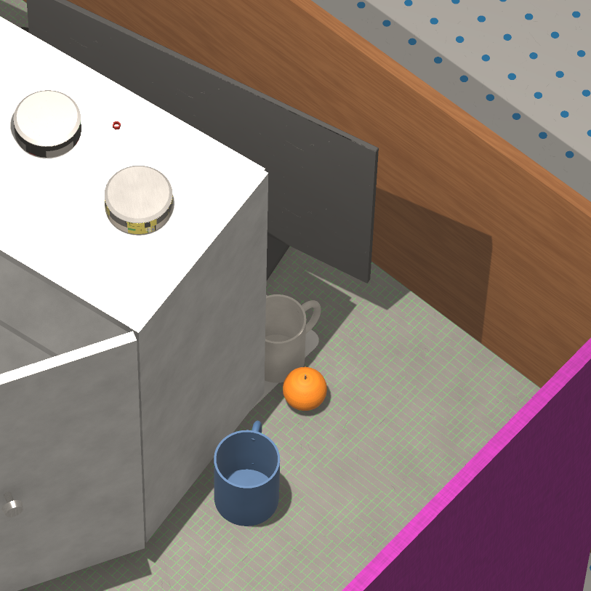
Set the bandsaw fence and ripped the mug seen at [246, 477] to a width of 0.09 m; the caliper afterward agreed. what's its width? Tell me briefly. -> In reality, the mug seen at [246, 477] is 0.09 m wide.
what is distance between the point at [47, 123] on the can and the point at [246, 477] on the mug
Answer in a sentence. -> The direct distance between the point at [47, 123] on the can and the point at [246, 477] on the mug works out to 0.69 m.
